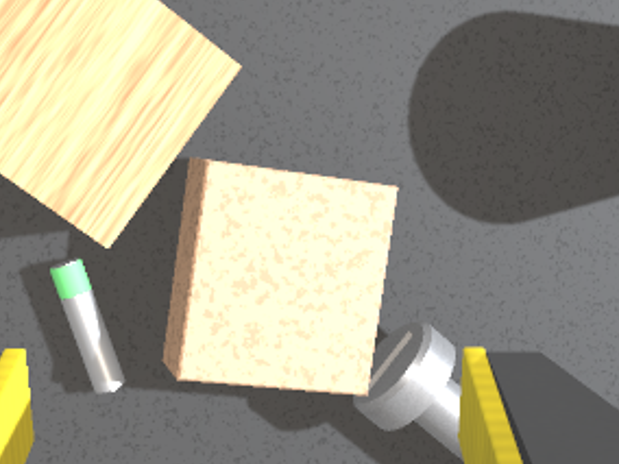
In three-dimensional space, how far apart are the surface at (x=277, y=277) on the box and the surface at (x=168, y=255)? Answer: About 43 mm.
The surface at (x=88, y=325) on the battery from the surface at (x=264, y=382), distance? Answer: About 60 mm.
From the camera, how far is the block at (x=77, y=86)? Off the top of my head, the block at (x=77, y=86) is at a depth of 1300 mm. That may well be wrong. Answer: About 314 mm.
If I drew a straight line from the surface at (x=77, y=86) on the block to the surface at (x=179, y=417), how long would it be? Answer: About 132 mm.
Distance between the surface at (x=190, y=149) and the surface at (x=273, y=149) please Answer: About 28 mm.
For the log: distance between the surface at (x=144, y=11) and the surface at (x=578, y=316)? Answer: About 208 mm.
